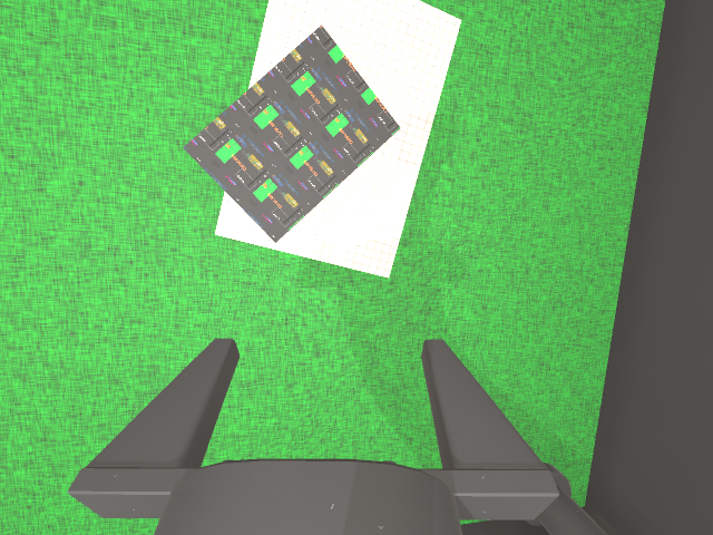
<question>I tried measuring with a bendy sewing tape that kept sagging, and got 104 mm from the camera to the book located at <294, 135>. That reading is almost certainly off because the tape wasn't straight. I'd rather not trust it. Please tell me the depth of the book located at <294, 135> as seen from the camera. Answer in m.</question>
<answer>0.349 meters</answer>
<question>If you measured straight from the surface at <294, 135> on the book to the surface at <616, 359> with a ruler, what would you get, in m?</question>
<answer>0.589 meters</answer>
